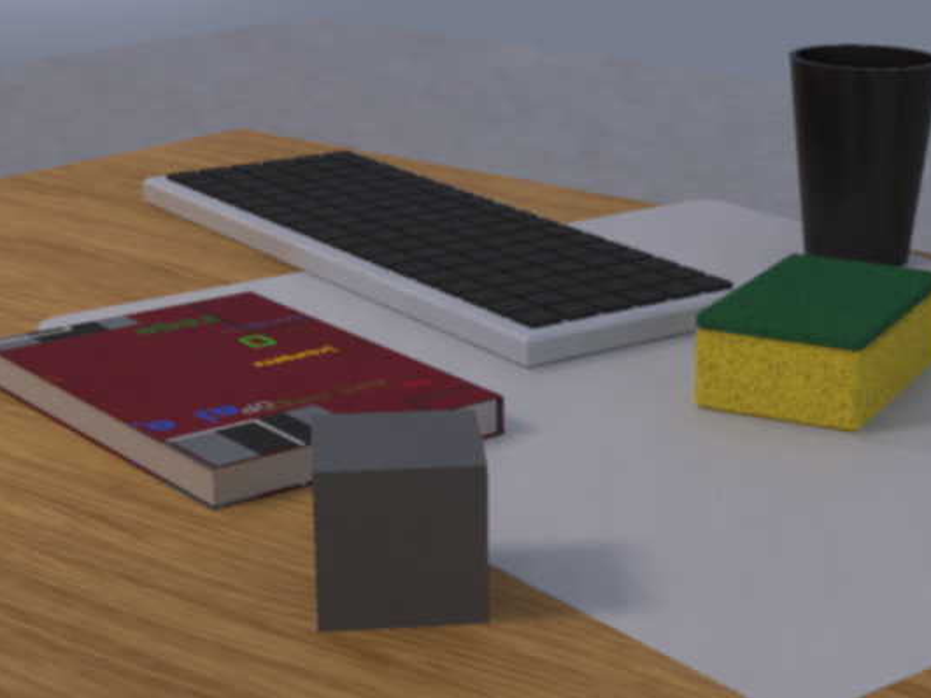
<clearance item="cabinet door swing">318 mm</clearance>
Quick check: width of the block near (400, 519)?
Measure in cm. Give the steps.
Depth: about 62.4 cm
Endpoints: (315, 523), (487, 517)
Apparent size = sqrt((487 - 315)^2 + (523 - 517)^2) = 172 px
Focal length: about 2100 px
Physical size = depth * apparent size / focal length = 62.4 * 172 / 2100 = 5.1 cm
